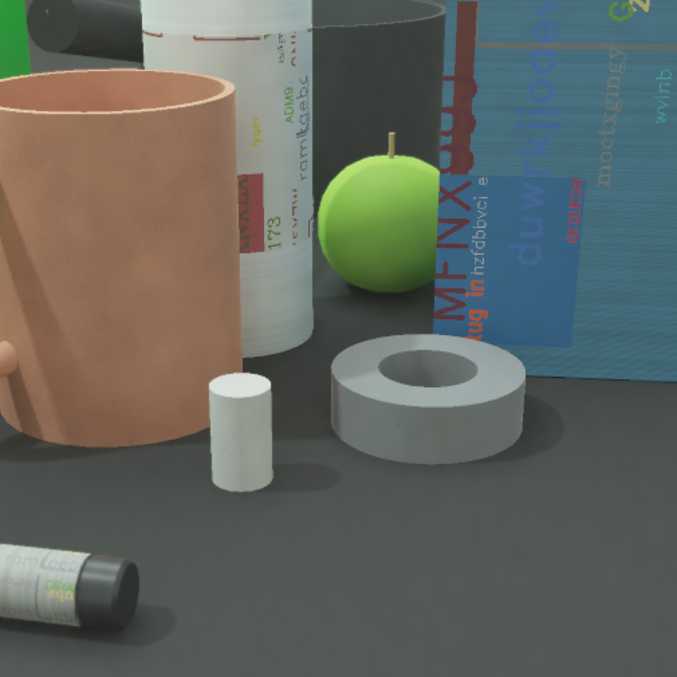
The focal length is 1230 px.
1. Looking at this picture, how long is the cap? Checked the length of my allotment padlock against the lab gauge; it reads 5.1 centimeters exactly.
roughly 3.4 centimeters
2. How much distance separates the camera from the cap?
roughly 34.9 centimeters
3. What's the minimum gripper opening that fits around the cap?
roughly 1.7 centimeters
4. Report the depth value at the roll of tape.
roughly 36.6 centimeters
